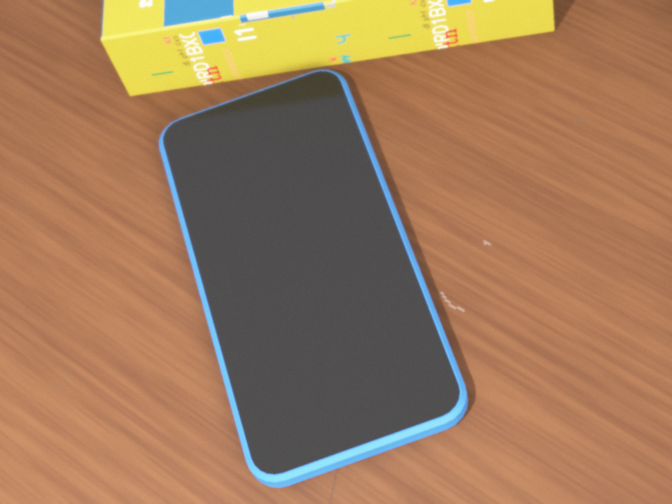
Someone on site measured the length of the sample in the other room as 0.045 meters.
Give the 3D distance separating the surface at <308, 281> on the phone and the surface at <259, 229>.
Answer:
The vector from the surface at <308, 281> on the phone to the surface at <259, 229> has a length of 0.029 meters.
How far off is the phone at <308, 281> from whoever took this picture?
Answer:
Relative to the camera, the phone at <308, 281> sits at a depth of 0.45 meters.
